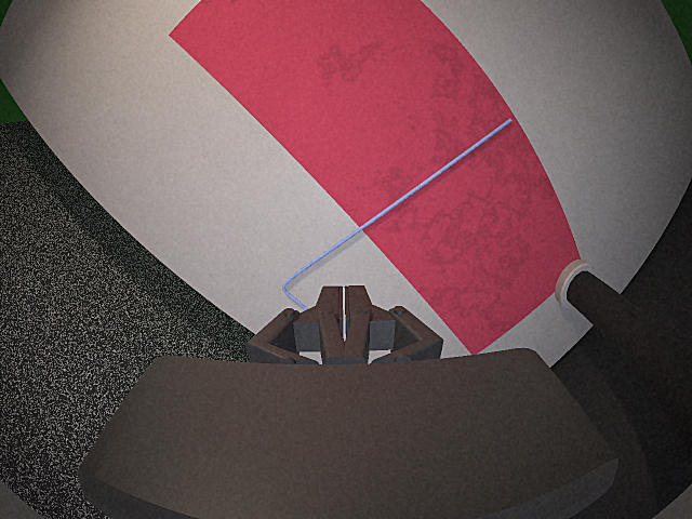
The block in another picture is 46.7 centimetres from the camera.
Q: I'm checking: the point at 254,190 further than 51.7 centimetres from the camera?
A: No
